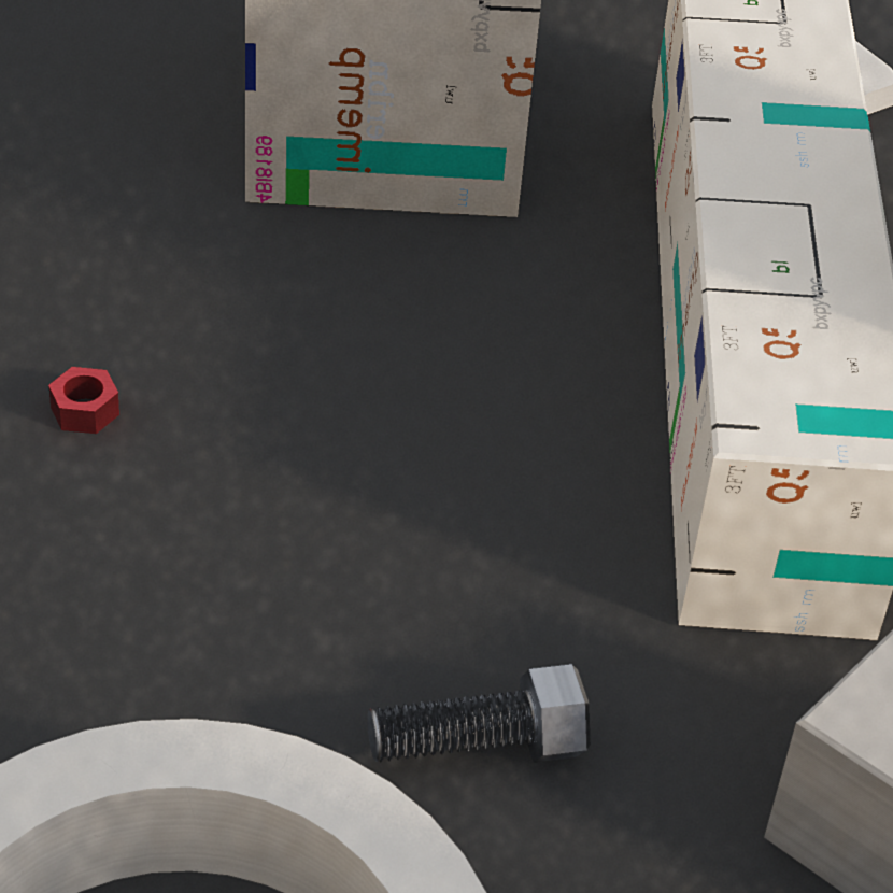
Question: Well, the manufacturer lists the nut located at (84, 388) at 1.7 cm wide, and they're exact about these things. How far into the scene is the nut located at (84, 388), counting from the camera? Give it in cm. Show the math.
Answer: Real span = 1.7 cm (as stated)
Edges: (51, 400), (117, 400)
Span in pixels = 117 − 51 = 66 px
Focal length ≈ 2190 px
Distance from the camera = focal length × real span / span in pixels = 2190 × 1.7 / 66 = 56.4 cm
